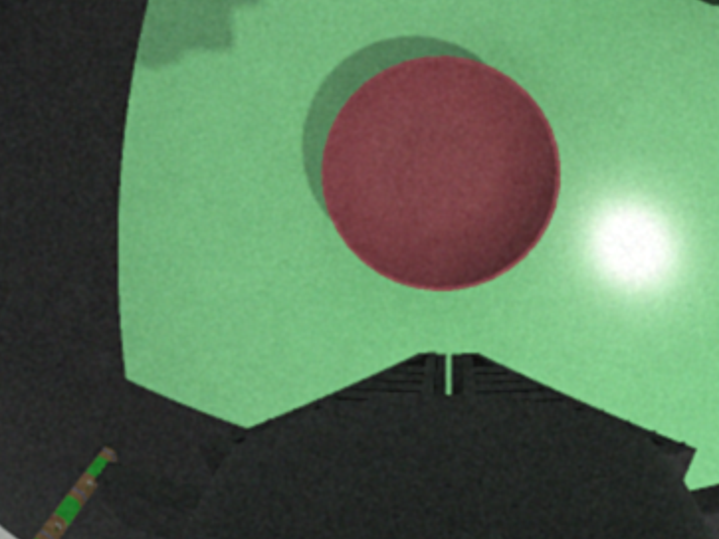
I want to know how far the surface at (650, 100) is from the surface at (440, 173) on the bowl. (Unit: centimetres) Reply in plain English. Looks like 15.5cm.
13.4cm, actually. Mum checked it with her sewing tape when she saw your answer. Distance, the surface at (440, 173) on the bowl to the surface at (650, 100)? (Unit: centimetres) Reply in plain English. It comes to 13.4cm.
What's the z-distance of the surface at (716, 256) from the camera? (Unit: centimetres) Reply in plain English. It's 23.7cm away.
